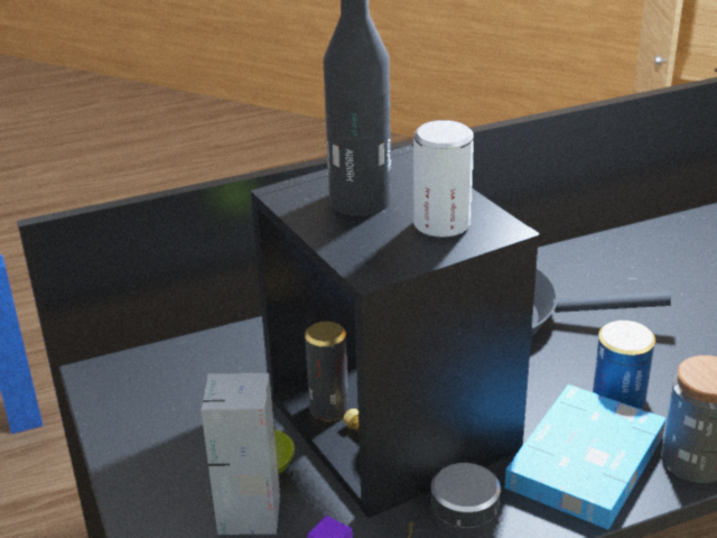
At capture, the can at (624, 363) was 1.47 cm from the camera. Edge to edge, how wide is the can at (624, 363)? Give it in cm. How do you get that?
1.47 cm can't be right, so I'll go by the picture.
Depth: about 146.8 cm
Edge pixels: (596, 359), (650, 367)
Size in pixels = sqrt((650 - 596)^2 + (367 - 359)^2) = 55 px
Focal length: about 1090 px
Physical size = depth * size in pixels / focal length = 146.8 * 55 / 1090 = 7.4 cm
